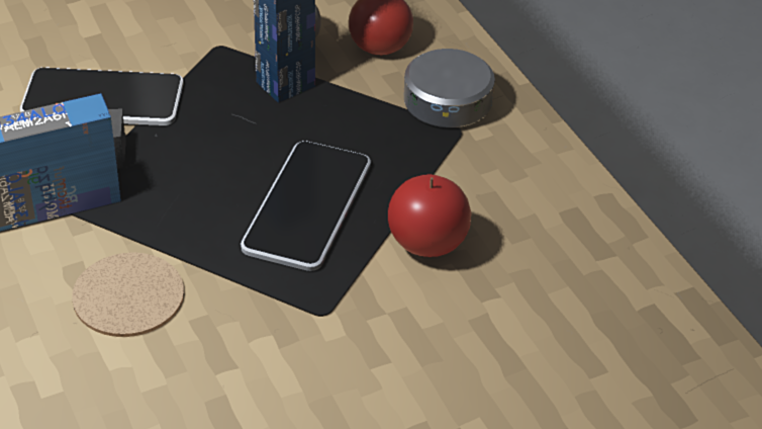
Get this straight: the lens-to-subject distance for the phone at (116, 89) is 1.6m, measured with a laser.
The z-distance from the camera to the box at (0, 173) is 1.4m.
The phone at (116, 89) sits 1.6m from the camera.
